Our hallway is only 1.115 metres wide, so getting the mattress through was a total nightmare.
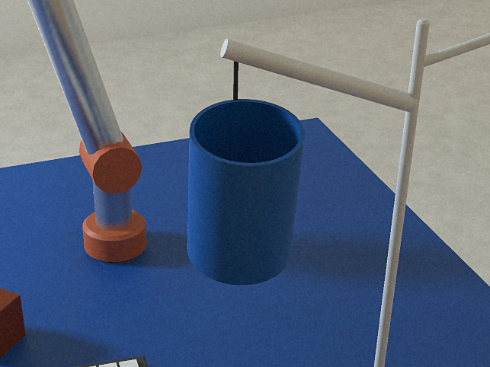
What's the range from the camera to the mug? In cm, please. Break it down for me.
Actual size ~ 7.1 cm
Edge pixels: (188, 191), (297, 193)
Size in pixels = sqrt((297 - 188)**2 + (193 - 191)**2) = 109 px
Focal length ~ 980 px
Distance from the camera = focal length * actual size / size in pixels = 980 * 7.1 / 109 = 63.8 cm
